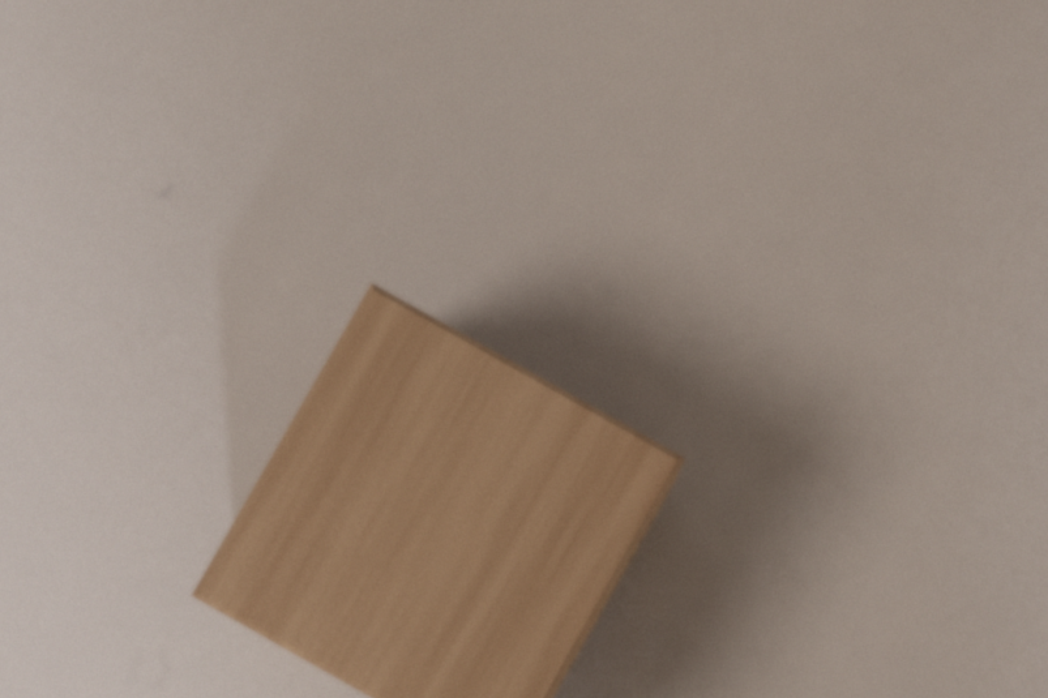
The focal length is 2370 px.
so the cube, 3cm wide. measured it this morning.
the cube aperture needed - 3cm.
